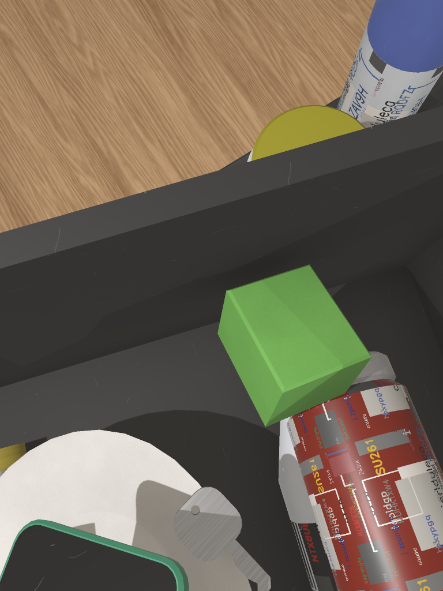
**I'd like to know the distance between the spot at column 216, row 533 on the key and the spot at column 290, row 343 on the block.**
8.9 cm.

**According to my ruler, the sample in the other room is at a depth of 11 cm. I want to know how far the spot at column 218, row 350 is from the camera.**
36.2 cm.

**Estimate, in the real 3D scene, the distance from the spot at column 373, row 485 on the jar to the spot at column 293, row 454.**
8.2 cm.

